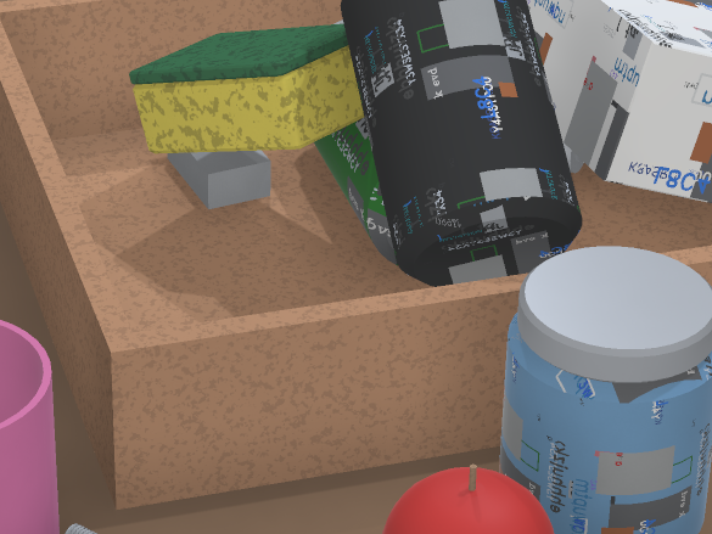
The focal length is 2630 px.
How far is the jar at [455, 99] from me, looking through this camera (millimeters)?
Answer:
Around 1061 millimeters.
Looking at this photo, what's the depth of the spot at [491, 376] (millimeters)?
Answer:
Around 1050 millimeters.
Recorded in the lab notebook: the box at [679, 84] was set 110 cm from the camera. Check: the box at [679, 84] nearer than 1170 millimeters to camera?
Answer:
Yes.
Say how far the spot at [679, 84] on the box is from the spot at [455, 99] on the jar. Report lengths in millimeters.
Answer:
Around 102 millimeters.
